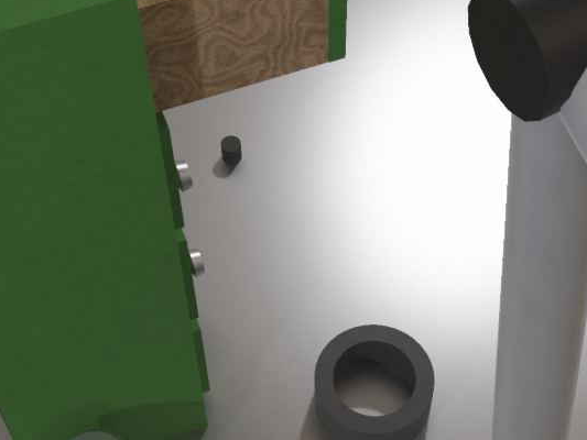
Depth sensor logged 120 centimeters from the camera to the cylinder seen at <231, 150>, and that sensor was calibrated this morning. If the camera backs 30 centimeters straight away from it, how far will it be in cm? 150 centimeters
